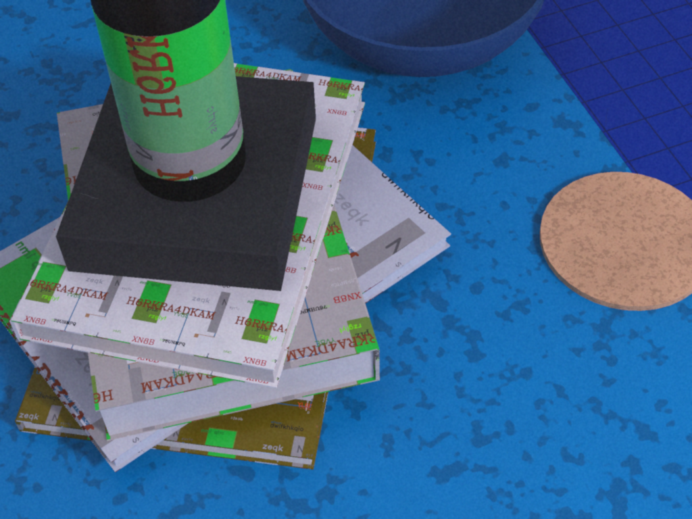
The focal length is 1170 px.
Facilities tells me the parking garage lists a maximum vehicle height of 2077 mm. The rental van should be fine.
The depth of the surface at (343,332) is 556 mm.
